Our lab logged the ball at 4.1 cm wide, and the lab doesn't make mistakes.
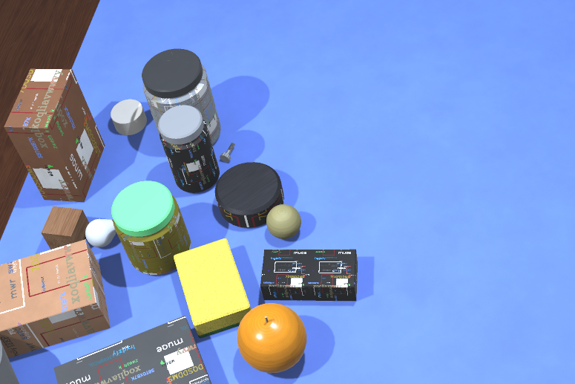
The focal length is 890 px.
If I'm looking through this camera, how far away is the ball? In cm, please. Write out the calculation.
Actual size = 4.1 cm (your figure)
Edge pixels: (266, 221), (300, 221)
Size in pixels = 300 - 266 = 34 px
Depth = focal length * actual size / size in pixels = 890 * 4.1 / 34 = 107.3 cm
